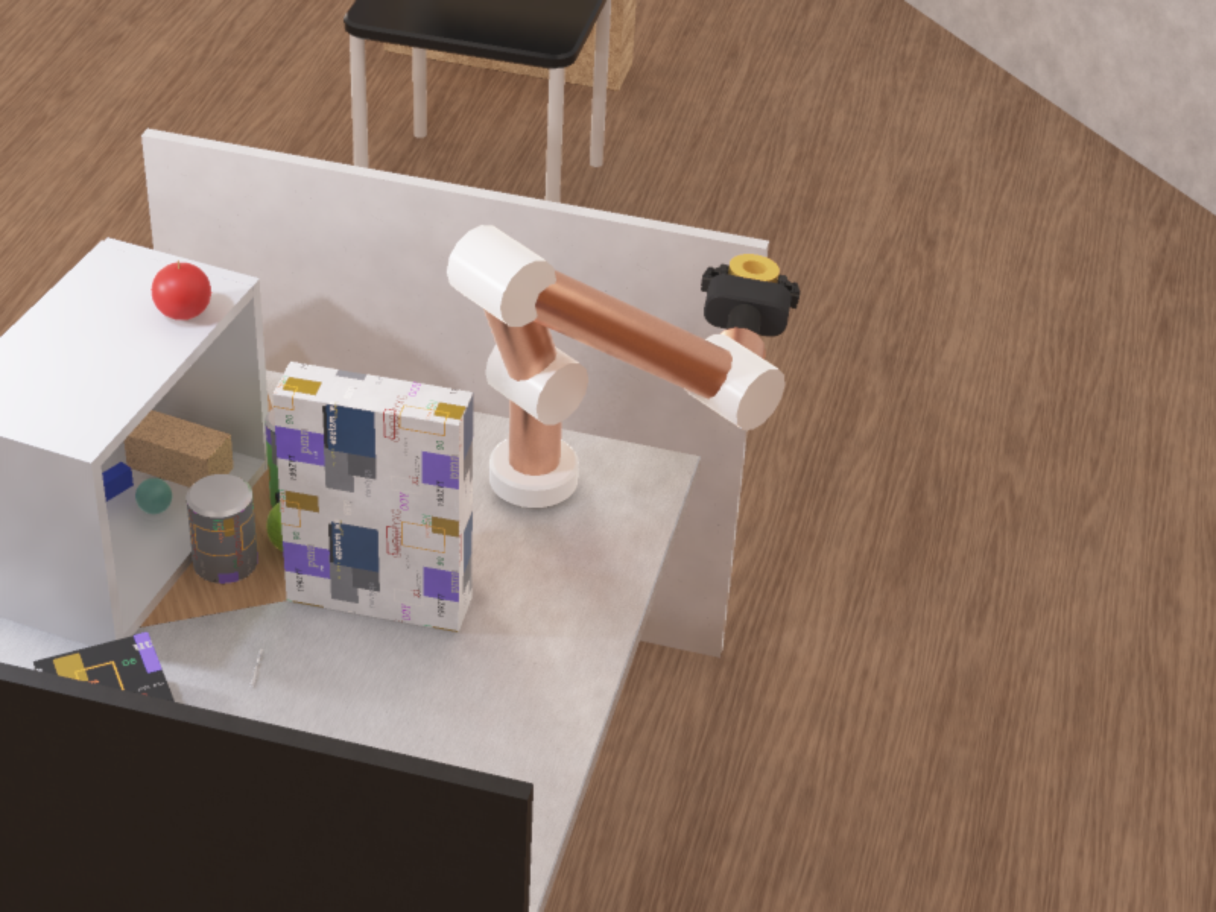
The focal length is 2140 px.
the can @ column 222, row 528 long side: 0.13 metres
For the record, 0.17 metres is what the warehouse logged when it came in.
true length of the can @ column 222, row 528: 0.17 metres
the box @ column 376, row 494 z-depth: 3.11 metres
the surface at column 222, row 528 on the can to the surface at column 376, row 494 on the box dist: 0.28 metres
